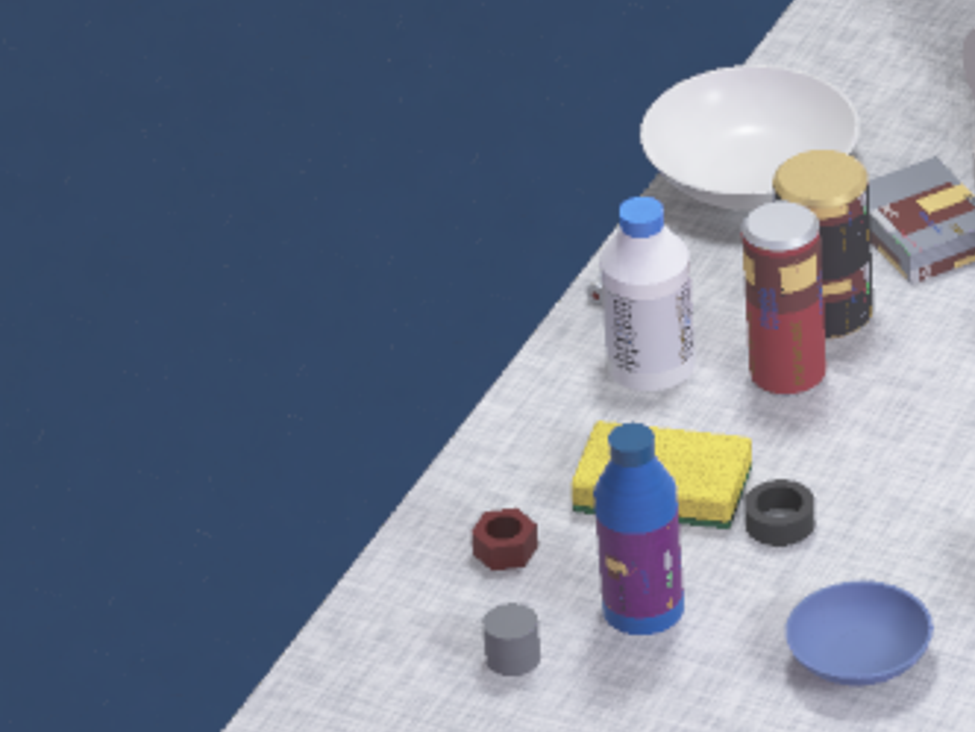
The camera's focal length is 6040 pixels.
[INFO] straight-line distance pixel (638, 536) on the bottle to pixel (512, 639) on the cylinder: 0.11 meters.
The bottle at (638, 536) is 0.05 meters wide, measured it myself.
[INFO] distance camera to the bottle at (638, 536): 3.81 meters.
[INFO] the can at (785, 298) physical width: 0.05 meters.
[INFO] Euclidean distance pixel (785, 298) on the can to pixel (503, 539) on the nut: 0.25 meters.
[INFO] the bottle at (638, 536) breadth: 0.05 meters.
